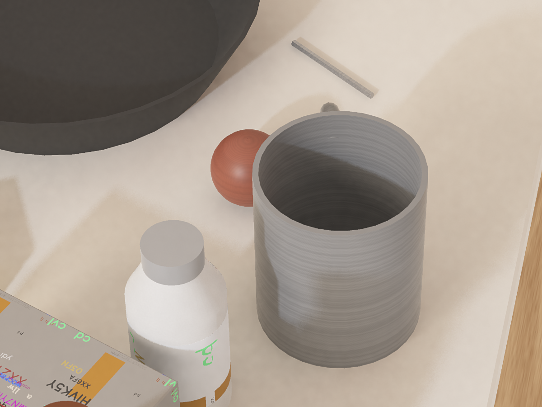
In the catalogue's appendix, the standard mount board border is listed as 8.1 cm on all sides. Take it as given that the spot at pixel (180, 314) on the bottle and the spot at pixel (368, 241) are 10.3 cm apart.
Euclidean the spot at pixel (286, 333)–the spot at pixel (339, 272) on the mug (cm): 6.7
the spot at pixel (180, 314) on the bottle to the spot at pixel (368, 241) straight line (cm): 10.3
